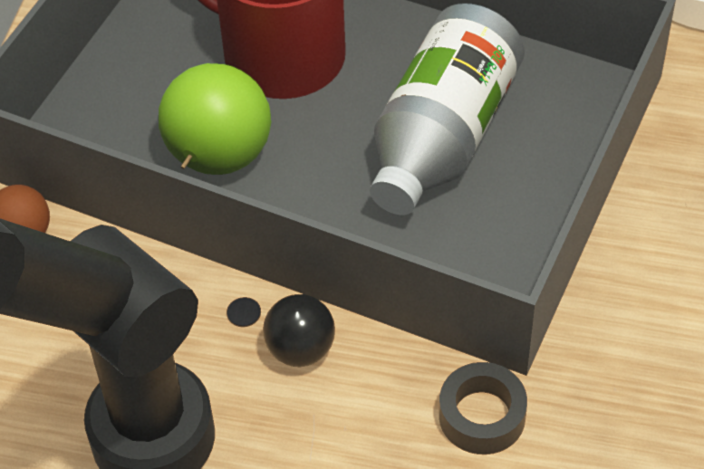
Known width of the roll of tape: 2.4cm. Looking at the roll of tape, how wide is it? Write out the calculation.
True size = 2.4 cm (given)
There's nothing to calculate: the width is 2.4 cm.
